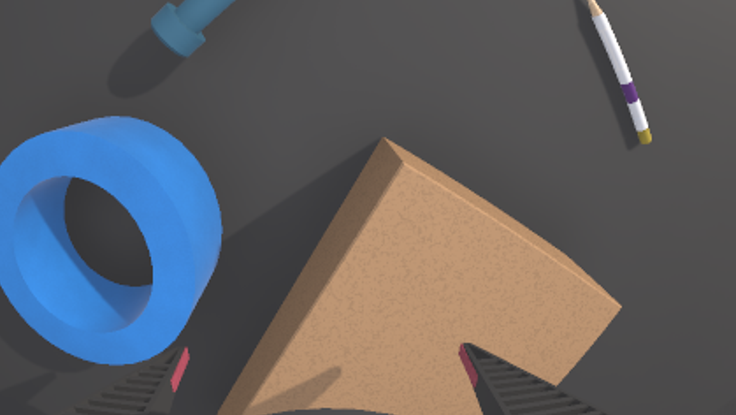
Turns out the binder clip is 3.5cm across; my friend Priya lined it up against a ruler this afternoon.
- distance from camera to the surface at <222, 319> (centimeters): 22.4
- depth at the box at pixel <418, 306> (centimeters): 16.2
